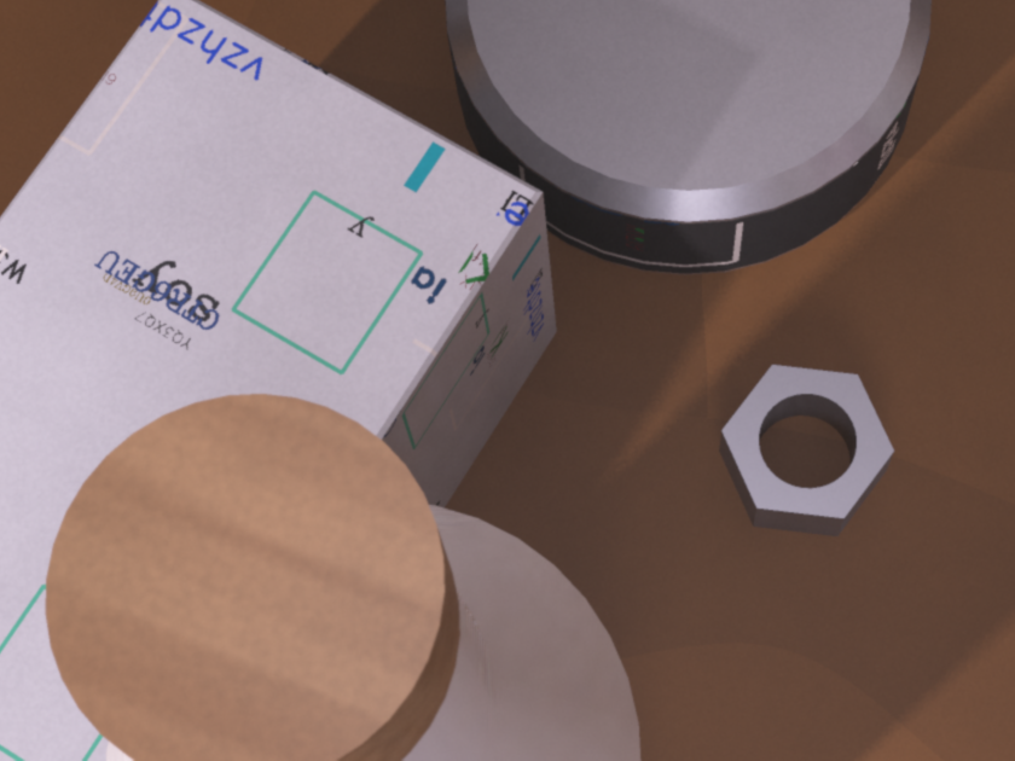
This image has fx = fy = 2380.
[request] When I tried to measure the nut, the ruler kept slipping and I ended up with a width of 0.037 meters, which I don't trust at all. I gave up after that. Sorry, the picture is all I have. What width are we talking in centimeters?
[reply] 2.9 centimetres.
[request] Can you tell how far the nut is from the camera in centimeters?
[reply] 41.3 centimetres.
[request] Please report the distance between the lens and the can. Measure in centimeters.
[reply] 40.9 centimetres.
